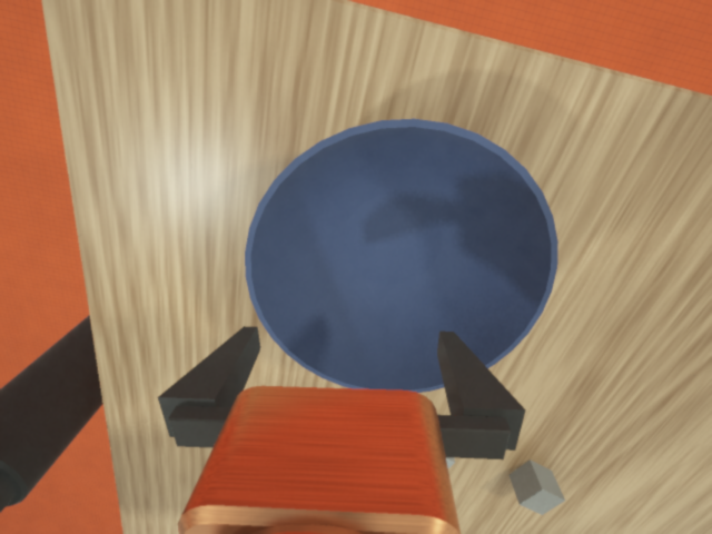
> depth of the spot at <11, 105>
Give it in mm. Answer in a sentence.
I'd estimate 767 millimeters.
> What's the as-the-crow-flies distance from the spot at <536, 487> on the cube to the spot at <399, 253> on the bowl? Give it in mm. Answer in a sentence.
I'd say 237 millimeters.
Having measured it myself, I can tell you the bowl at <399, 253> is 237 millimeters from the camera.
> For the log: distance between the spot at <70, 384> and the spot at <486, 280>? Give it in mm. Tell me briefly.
Straight line: 468 millimeters.
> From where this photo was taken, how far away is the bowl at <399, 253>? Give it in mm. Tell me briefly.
Using the given value, 237 millimeters.
